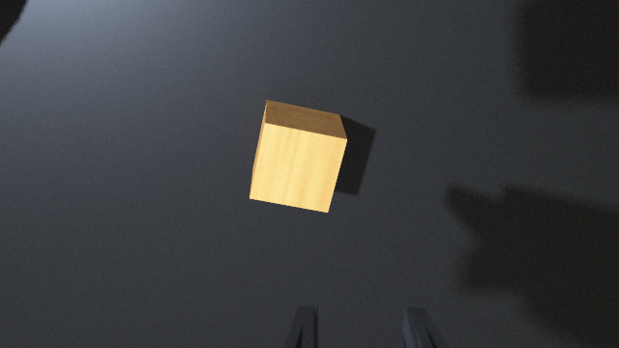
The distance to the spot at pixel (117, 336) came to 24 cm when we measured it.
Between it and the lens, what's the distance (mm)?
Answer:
240
